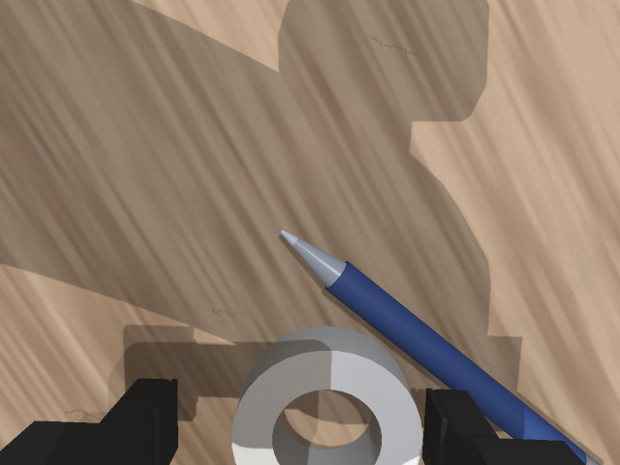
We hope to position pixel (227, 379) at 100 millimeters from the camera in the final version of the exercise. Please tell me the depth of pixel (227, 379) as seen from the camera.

152 millimeters

